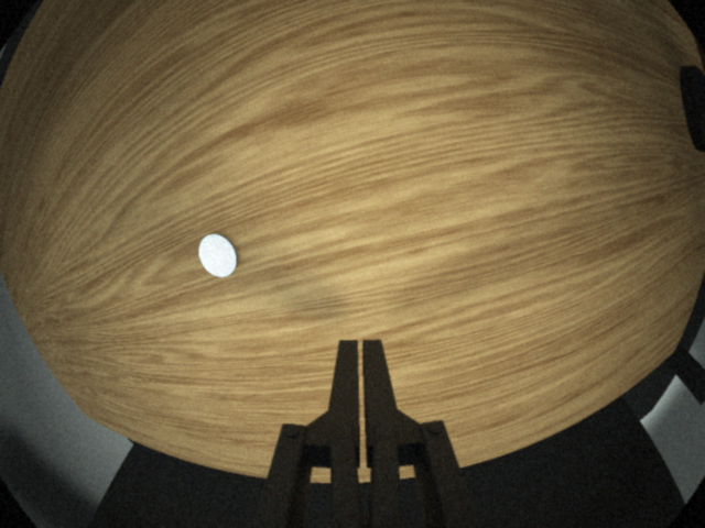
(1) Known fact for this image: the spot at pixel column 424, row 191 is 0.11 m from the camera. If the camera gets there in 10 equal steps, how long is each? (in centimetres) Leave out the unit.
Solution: 1.1
